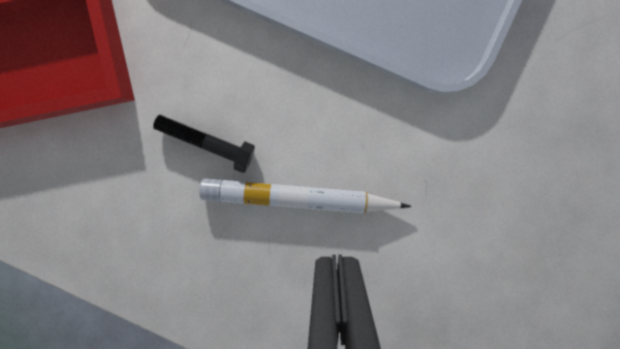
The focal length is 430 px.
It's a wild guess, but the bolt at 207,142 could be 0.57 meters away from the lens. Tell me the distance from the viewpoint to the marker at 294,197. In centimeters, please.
25.1
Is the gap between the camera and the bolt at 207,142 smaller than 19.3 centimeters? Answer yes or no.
no
